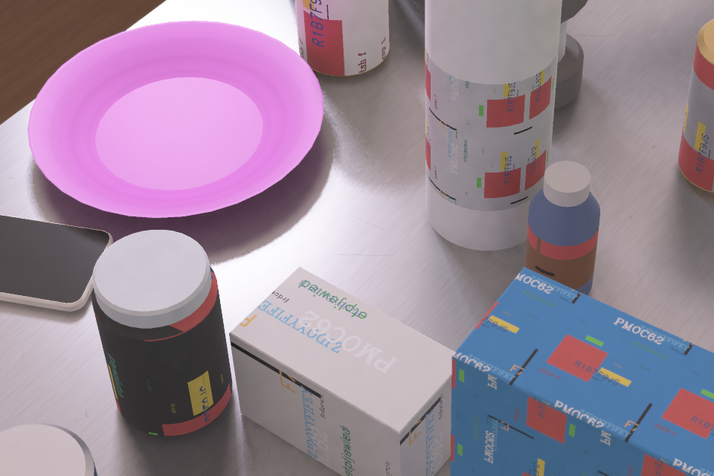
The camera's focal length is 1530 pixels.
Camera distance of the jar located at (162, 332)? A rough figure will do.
91 cm
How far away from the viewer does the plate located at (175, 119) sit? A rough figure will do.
120 cm
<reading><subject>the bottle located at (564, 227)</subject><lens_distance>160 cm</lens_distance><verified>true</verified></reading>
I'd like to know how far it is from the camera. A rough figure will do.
160 cm
